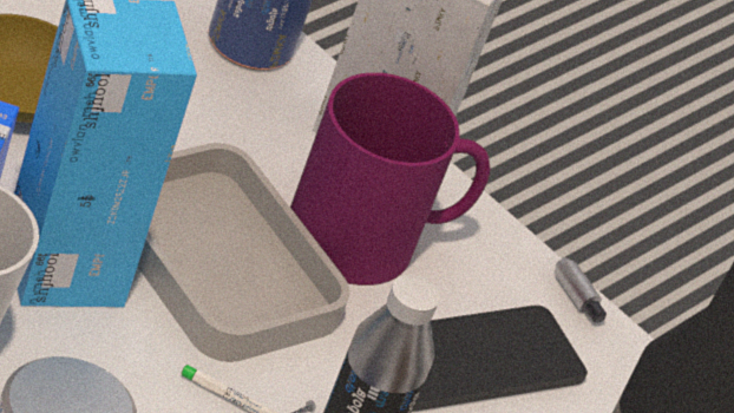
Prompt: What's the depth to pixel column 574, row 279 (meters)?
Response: roughly 1.98 metres

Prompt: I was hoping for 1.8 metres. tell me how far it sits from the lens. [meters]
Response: roughly 1.98 metres

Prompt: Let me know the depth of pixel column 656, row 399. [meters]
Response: roughly 1.66 metres

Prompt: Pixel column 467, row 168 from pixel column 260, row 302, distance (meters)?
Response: roughly 1.58 metres

